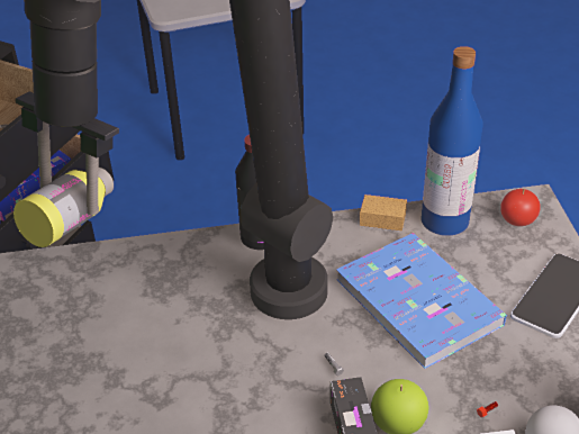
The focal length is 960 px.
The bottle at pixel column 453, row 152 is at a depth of 138.7 cm.
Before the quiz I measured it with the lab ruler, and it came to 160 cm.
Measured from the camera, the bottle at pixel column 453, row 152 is 160 cm away.
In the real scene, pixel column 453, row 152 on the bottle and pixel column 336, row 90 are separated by 209.7 cm, point to point.
